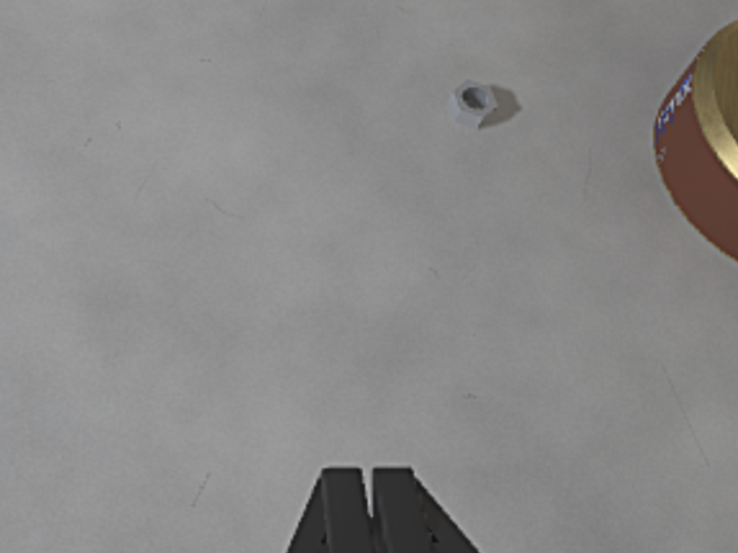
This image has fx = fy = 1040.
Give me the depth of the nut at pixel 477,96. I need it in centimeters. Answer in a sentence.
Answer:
The depth at the nut at pixel 477,96 is 33.2 cm.
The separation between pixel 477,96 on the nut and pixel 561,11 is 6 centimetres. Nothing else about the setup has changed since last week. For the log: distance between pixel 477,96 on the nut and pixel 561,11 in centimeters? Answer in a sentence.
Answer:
The vector from pixel 477,96 on the nut to pixel 561,11 has a length of 6 cm.
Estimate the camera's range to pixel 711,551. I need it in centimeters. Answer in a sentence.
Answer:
In camera coordinates, pixel 711,551 has a depth of 30.2 cm.
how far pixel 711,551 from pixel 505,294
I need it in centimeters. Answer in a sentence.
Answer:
From pixel 711,551 to pixel 505,294 it is 9.2 cm.
